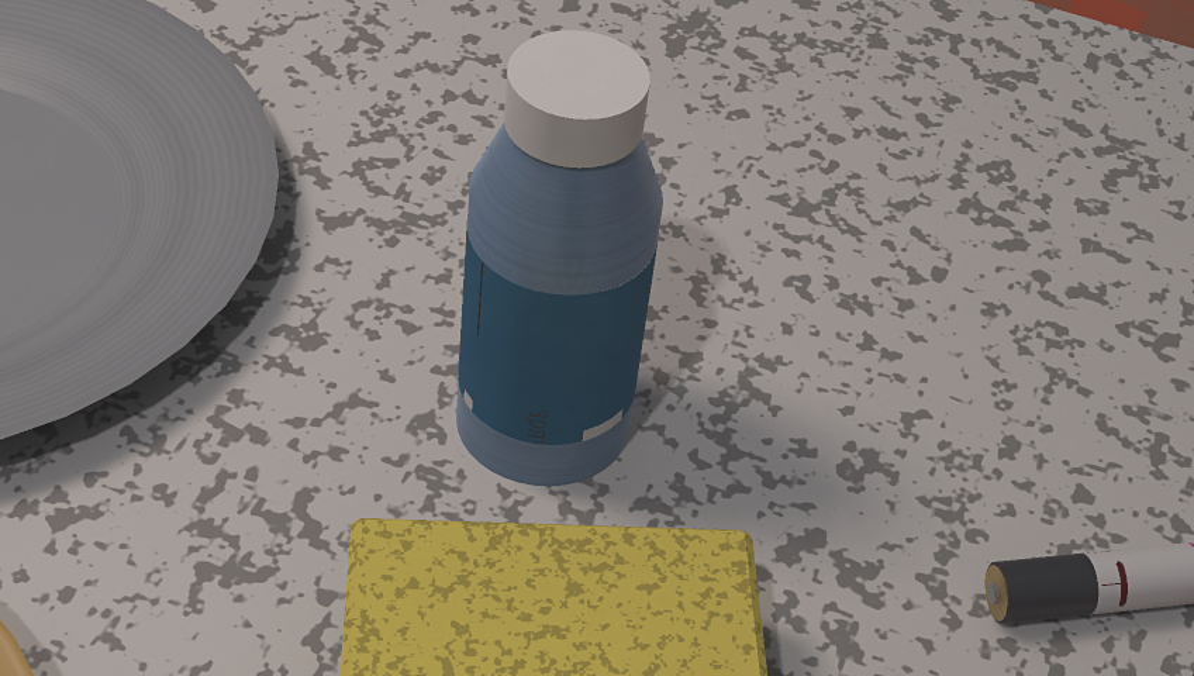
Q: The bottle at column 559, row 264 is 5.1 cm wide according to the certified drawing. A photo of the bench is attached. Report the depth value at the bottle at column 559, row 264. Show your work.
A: Actual size ~ 5.1 cm (given)
Endpoints: (464, 251), (654, 264)
Size in the image = sqrt((654 - 464)**2 + (264 - 251)**2) = 190 px
Focal length ~ 1990 px
Depth = focal length * actual size / size in the image = 1990 * 5.1 / 190 = 53.4 cm
